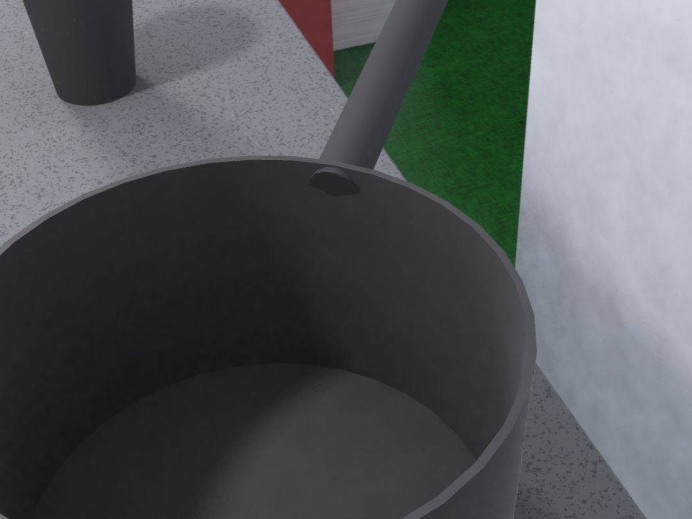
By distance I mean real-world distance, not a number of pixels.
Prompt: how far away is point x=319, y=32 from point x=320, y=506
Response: 71.5 in

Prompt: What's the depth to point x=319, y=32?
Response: 86.2 in

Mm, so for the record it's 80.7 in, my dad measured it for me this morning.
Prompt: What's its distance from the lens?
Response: 80.7 in

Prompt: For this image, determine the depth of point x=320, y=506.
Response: 16.7 in

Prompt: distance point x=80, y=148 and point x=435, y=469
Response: 11.8 in

